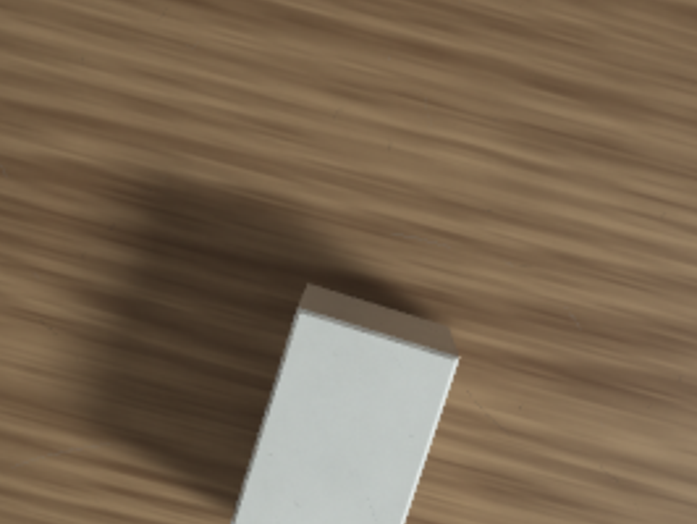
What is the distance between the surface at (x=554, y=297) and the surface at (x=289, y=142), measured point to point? Approximately 104 mm.
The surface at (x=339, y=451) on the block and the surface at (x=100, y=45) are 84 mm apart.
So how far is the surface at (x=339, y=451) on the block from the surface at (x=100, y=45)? 84 mm.
